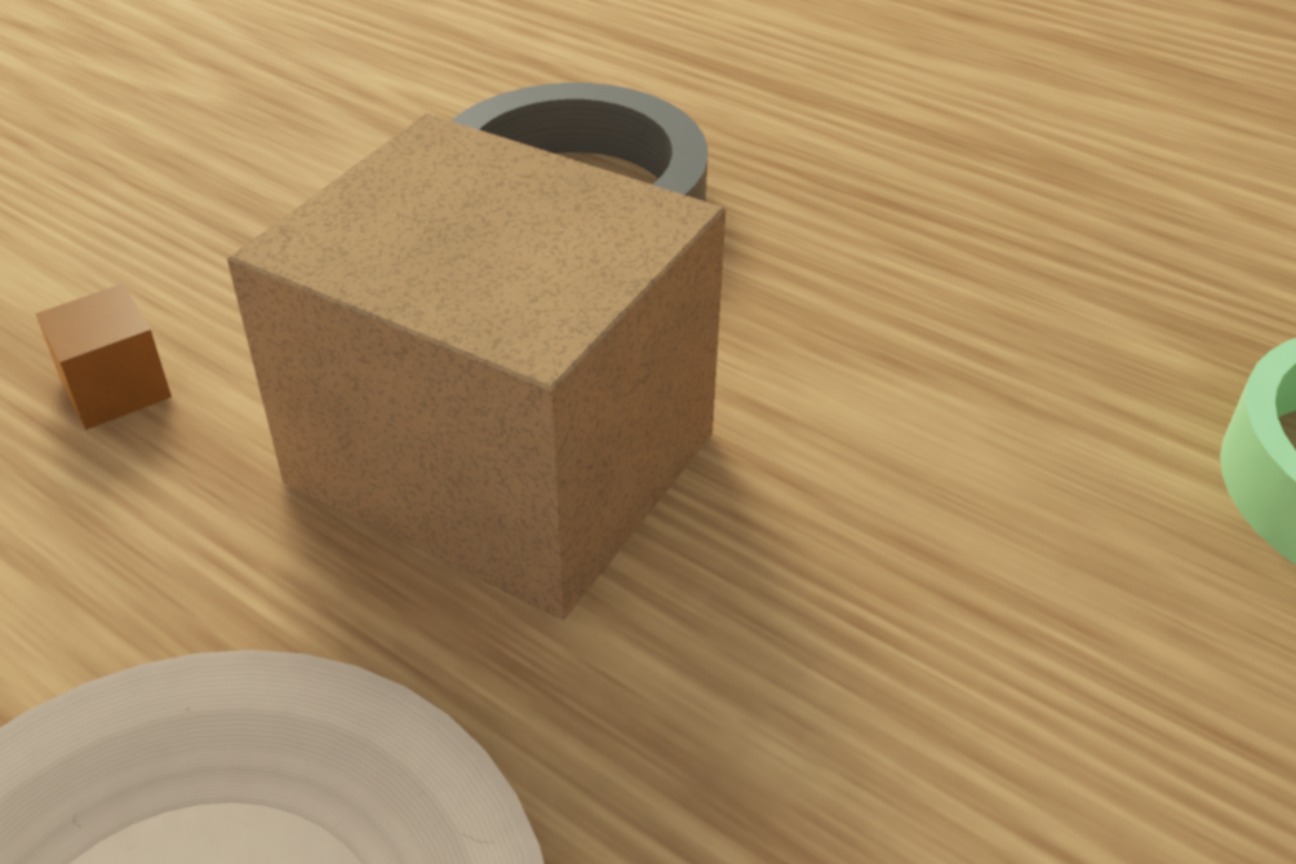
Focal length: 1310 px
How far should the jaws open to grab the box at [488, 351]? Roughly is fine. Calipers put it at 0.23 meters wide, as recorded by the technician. 0.23 meters
